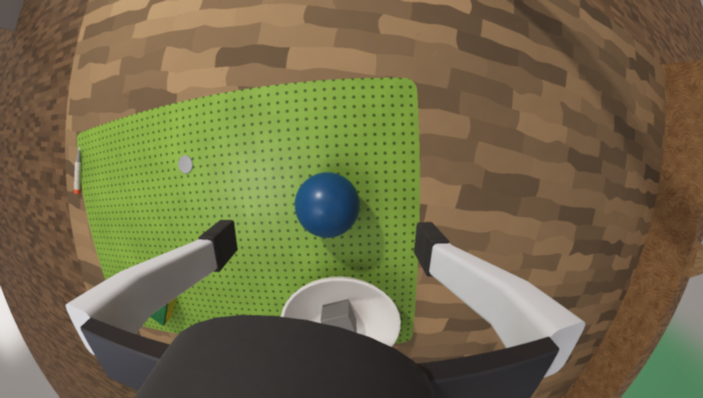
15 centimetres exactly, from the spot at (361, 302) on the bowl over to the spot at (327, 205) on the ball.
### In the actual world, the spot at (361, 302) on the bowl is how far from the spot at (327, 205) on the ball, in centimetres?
15

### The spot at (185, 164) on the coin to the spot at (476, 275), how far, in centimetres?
30.9

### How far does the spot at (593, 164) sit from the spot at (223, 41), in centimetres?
50.9

